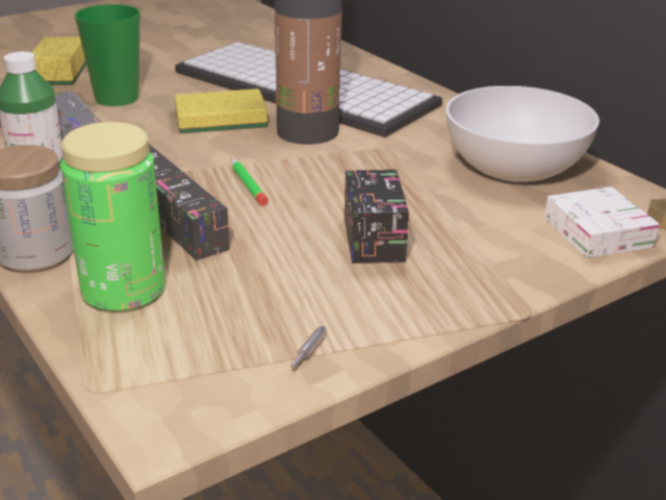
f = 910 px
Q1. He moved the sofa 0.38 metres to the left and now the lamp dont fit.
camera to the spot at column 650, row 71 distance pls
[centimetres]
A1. about 108.2 cm

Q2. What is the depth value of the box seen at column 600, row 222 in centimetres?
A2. about 86.4 cm

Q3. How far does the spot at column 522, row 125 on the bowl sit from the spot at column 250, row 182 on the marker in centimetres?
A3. about 33.6 cm

